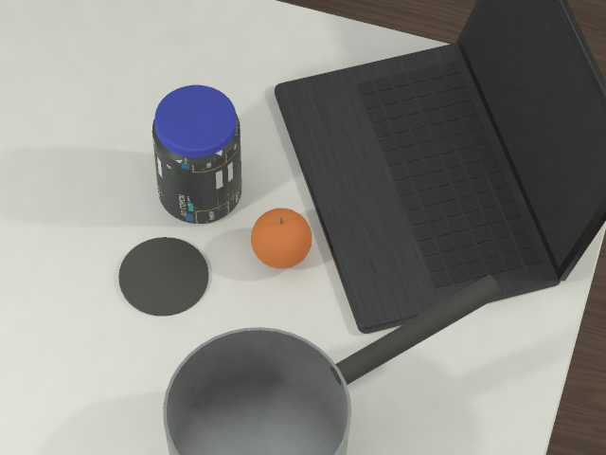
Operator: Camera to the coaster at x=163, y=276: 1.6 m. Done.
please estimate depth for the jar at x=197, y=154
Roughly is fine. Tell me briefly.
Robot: The distance between the lens and the jar at x=197, y=154 is 1.5 m.
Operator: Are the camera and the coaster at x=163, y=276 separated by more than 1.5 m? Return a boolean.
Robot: True
